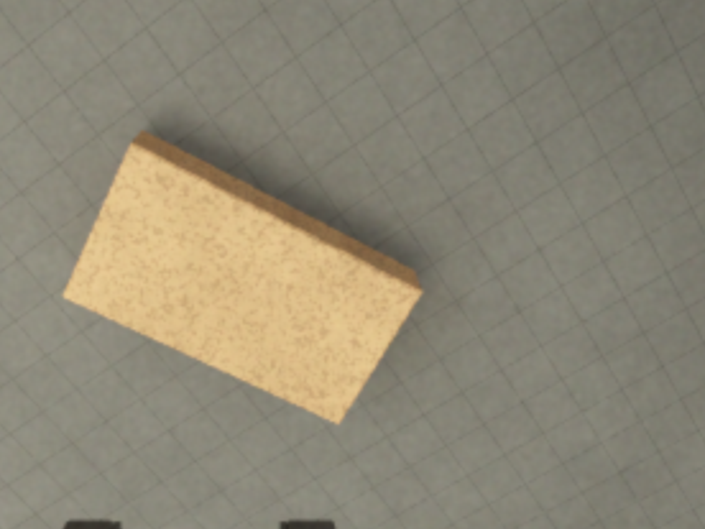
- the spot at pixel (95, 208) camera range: 28 cm
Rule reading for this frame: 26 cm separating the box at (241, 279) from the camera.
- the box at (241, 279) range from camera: 26 cm
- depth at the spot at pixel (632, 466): 32 cm
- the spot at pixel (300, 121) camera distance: 27 cm
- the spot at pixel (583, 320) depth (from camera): 30 cm
